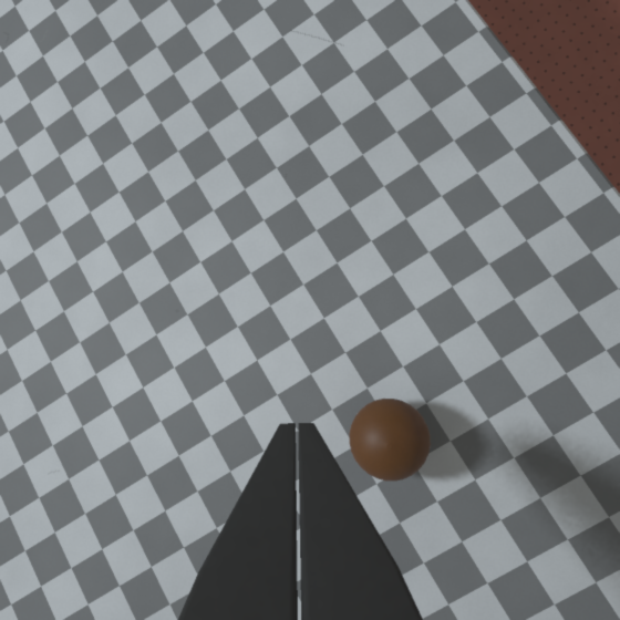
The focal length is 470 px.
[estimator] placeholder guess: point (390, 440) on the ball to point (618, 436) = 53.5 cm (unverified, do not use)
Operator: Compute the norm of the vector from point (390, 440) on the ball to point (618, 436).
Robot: Roughly 8.8 cm in a straight line.
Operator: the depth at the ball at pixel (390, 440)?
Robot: About 15.8 cm from the camera.
